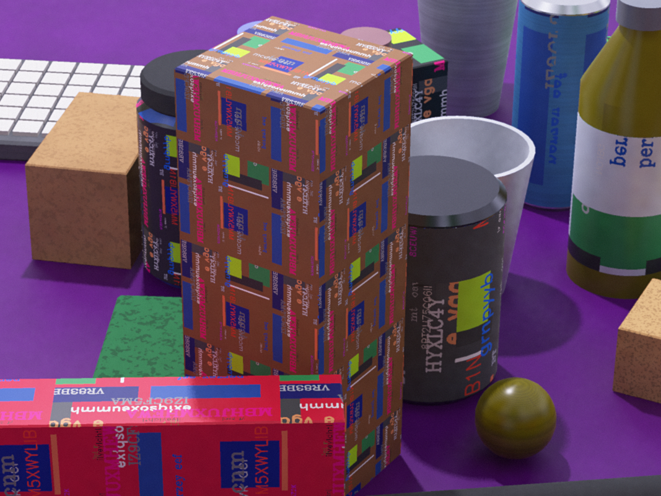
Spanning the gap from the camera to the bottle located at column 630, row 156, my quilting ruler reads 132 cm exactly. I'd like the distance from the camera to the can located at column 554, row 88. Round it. 143 cm.
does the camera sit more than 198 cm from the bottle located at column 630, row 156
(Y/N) N.
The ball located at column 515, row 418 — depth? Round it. 117 cm.
